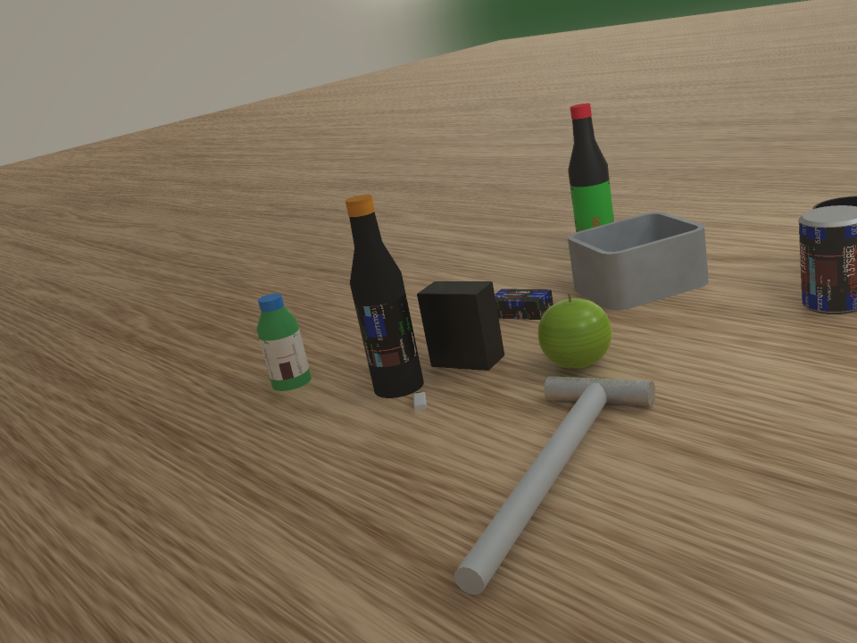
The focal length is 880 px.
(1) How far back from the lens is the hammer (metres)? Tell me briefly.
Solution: Around 0.767 m.
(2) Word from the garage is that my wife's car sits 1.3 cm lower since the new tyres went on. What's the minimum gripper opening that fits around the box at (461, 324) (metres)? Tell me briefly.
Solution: Around 0.092 m across.
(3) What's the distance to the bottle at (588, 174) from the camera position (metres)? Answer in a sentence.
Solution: I'd say 1.312 m.
